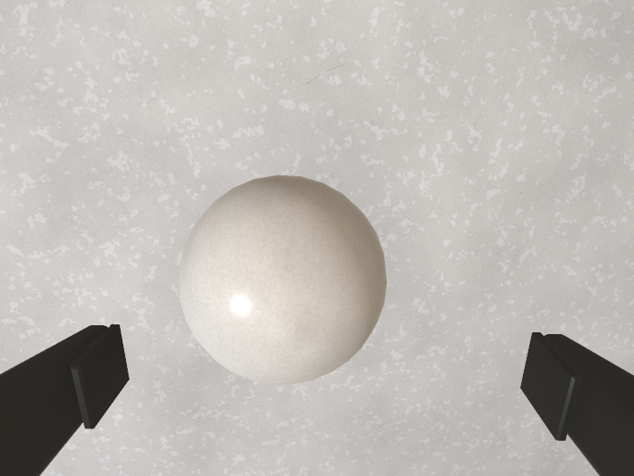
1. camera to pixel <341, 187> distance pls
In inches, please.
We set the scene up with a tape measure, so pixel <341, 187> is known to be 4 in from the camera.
4 in
